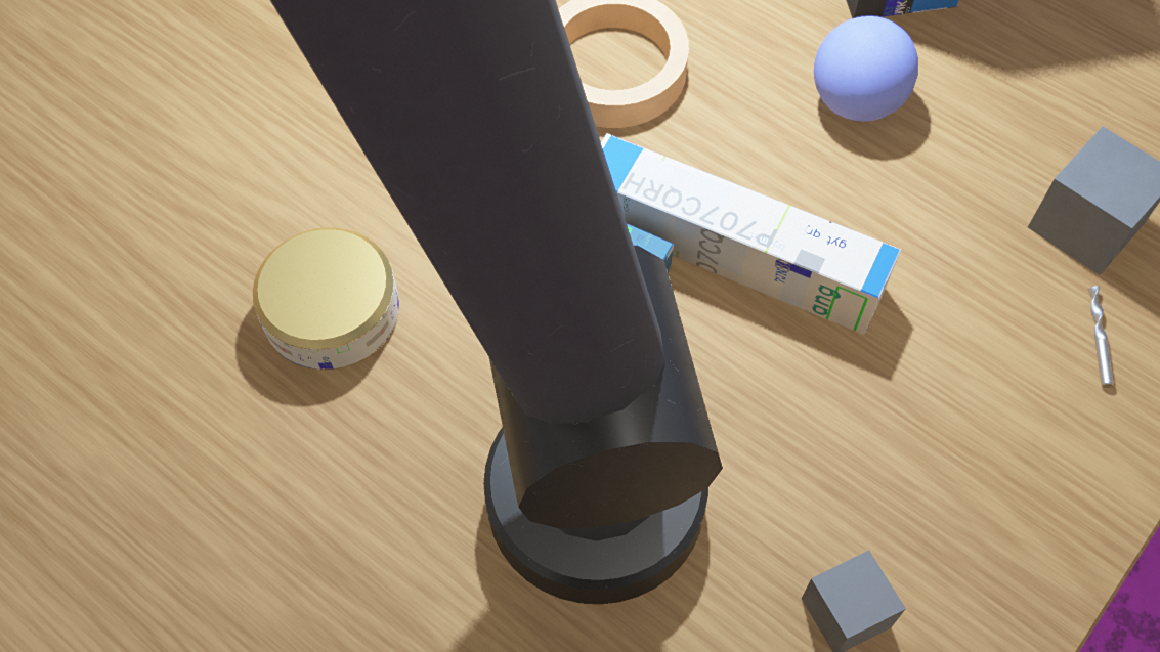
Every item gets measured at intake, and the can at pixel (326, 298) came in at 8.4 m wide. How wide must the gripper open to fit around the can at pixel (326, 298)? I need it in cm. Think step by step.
8.4 m can't be right, so I'll go by the picture.
Depth ≈ 75.8 cm
Edge pixels: (259, 321), (394, 276)
Span in pixels = sqrt((394 - 259)^2 + (321 - 276)^2) = 142 px
Focal length ≈ 1270 px
True span = depth * span in pixels / focal length = 75.8 * 142 / 1270 = 8.5 cm
